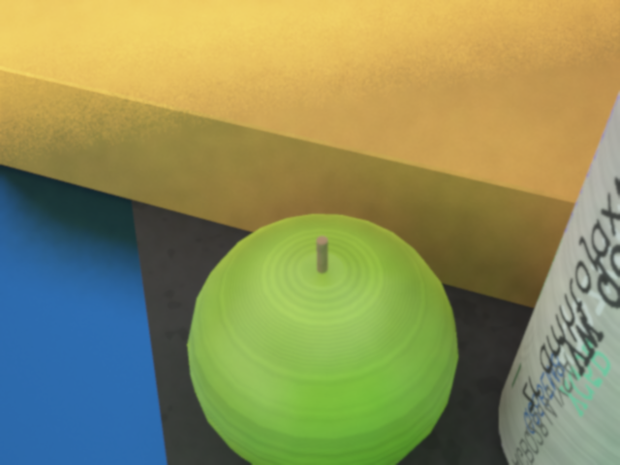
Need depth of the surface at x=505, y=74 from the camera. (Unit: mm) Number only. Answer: 228
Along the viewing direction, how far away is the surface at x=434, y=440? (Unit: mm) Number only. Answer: 200
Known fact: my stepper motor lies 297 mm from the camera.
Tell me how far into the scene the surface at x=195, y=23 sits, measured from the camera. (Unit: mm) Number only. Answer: 251
